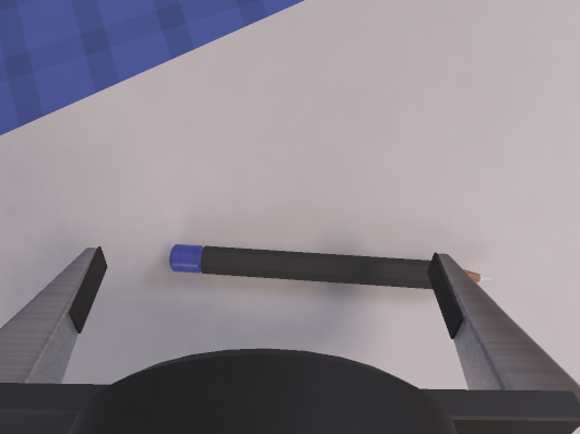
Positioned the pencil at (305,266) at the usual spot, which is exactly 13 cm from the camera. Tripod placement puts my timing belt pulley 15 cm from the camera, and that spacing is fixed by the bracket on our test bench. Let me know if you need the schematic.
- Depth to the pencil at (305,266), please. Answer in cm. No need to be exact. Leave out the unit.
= 13
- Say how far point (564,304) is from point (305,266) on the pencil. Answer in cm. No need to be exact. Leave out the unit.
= 8
